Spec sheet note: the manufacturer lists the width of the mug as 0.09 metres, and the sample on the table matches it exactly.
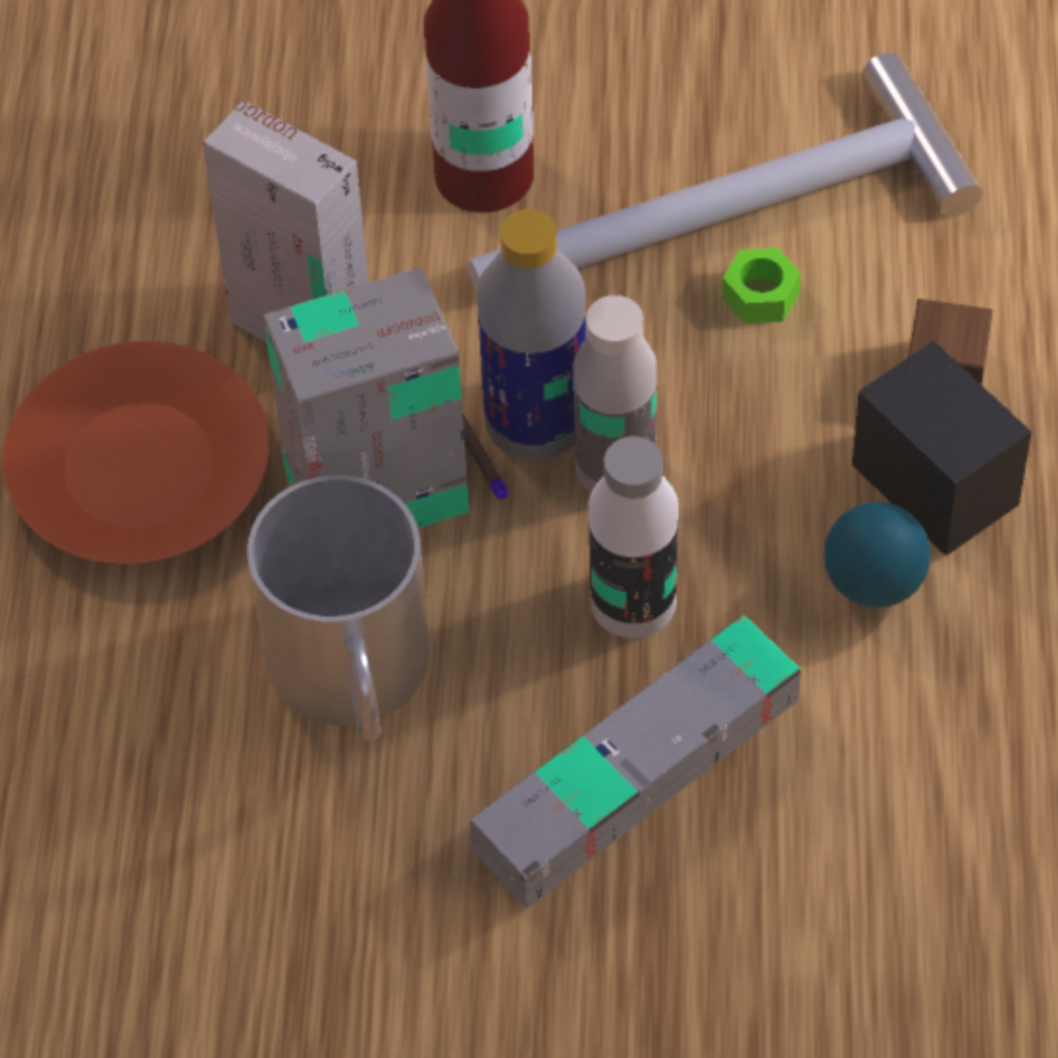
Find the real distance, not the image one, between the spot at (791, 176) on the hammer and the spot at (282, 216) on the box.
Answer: around 0.34 metres
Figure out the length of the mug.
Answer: around 0.14 metres
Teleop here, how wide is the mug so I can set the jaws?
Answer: 0.09 metres
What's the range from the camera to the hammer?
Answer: around 2.11 metres
